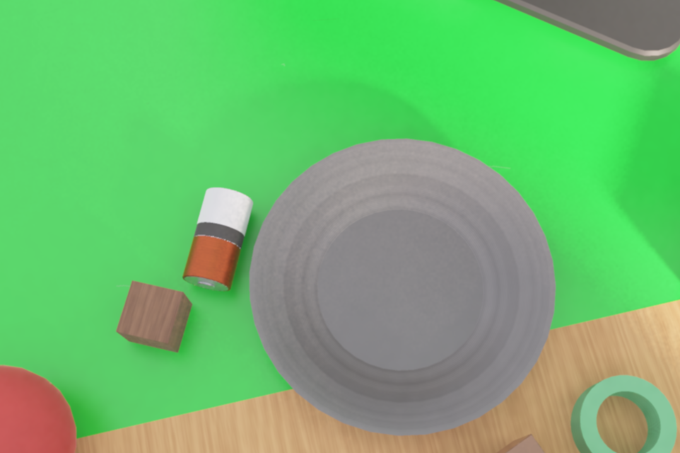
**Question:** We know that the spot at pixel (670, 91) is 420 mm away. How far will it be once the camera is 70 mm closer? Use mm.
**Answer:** 350 mm.

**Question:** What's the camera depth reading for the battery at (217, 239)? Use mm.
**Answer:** Around 374 mm.

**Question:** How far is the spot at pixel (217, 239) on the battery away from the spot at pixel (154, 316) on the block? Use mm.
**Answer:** Around 43 mm.

